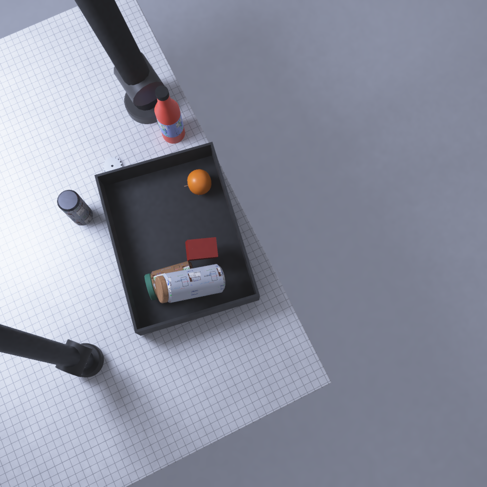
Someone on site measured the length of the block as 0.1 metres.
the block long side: 0.1 metres
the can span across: 0.07 metres
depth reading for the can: 1.99 metres
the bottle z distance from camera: 2.03 metres
